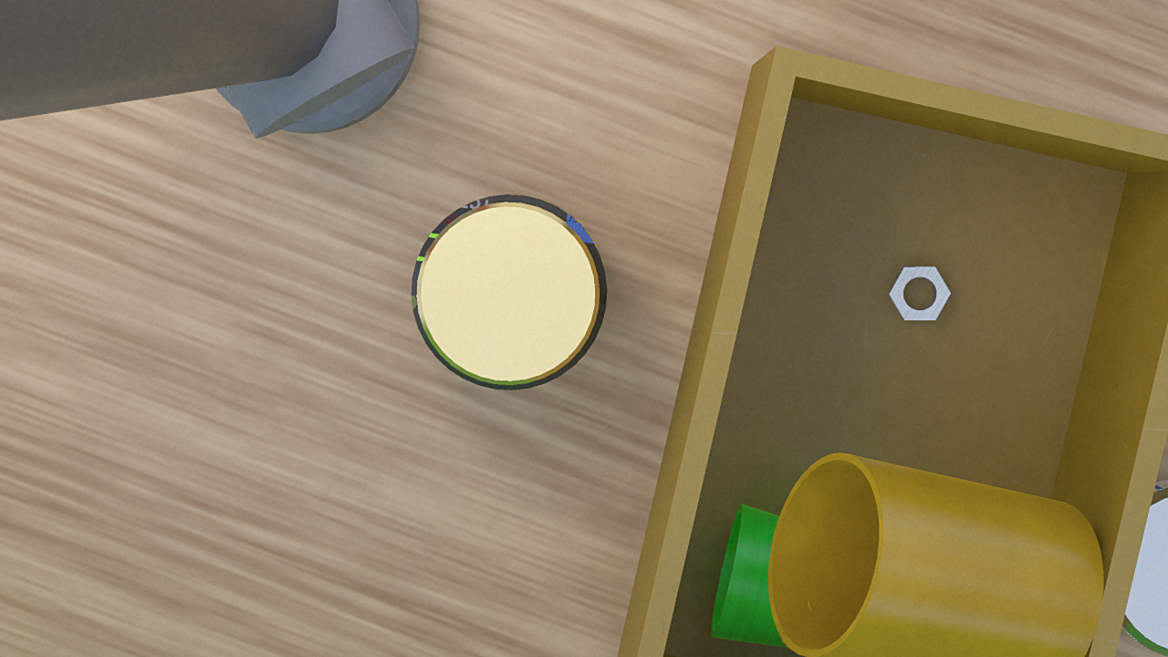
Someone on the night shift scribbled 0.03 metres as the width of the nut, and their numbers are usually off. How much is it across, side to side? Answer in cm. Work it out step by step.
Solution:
Depth ≈ 134.6 cm
Endpoints: (886, 293), (950, 293)
Apparent size = 950 - 886 = 64 px
Focal length ≈ 2790 px
Actual size = depth × apparent size / focal length = 134.6 × 64 / 2790 = 3.1 cm
